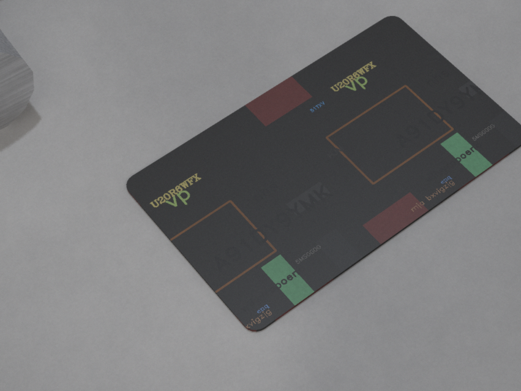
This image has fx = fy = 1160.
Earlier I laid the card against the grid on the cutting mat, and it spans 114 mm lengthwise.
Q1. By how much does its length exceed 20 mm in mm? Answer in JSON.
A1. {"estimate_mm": 94}

